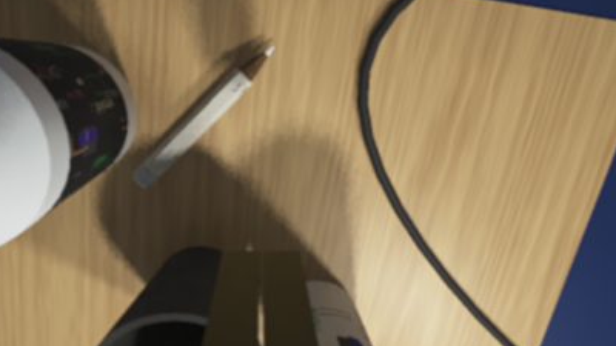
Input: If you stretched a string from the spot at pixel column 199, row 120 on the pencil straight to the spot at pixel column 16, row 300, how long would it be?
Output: That's roughly 0.144 metres.
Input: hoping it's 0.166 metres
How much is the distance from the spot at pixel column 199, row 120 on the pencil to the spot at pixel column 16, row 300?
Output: Approximately 0.144 metres.
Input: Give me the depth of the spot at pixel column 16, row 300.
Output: It's about 0.204 metres away.
